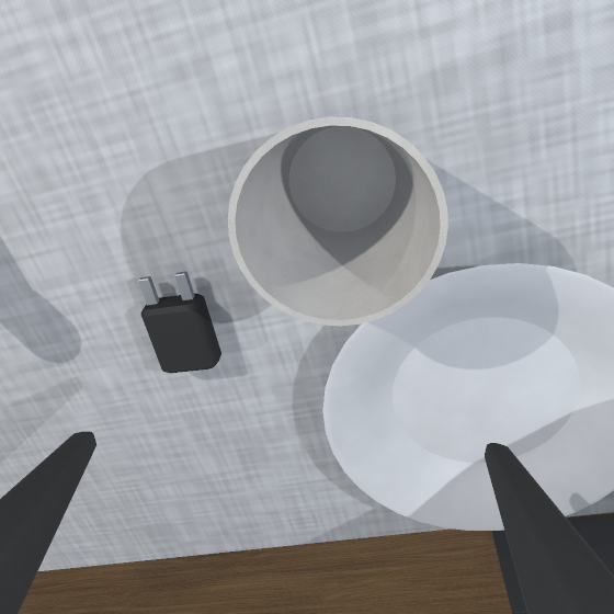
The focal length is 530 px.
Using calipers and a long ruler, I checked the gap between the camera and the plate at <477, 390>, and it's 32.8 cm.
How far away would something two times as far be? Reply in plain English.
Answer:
It works out to 65.6 cm.
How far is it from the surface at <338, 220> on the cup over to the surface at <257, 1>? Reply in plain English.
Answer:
The direct distance between the surface at <338, 220> on the cup and the surface at <257, 1> works out to 10.9 cm.
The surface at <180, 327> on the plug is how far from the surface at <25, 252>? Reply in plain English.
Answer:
The Euclidean distance from the surface at <180, 327> on the plug to the surface at <25, 252> measures 10.3 cm.
